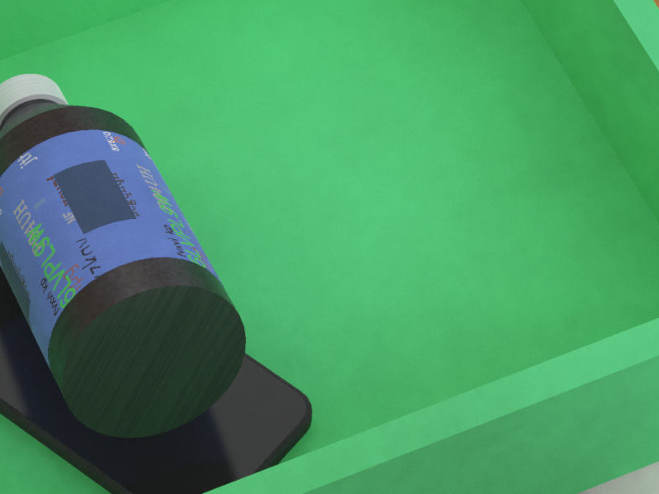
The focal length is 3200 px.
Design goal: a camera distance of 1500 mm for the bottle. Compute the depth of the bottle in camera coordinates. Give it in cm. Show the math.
True size ≈ 6.1 cm
Opposite edges: (14, 292), (180, 209)
Size in pixels = √((180 - 14)² + (292 - 209)²) = 186 px
Depth = focal length × true size / size in pixels = 3200 × 6.1 / 186 = 104.9 cm
